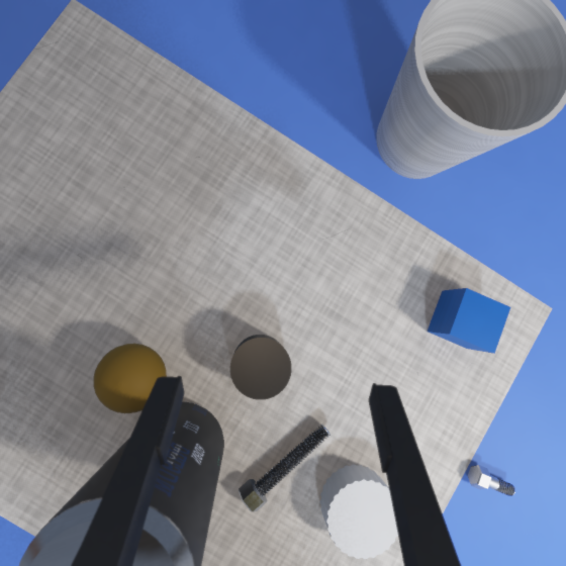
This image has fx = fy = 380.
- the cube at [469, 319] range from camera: 23 cm
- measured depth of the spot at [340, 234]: 26 cm
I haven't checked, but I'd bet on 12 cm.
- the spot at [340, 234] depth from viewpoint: 26 cm
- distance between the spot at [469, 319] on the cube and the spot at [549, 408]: 10 cm
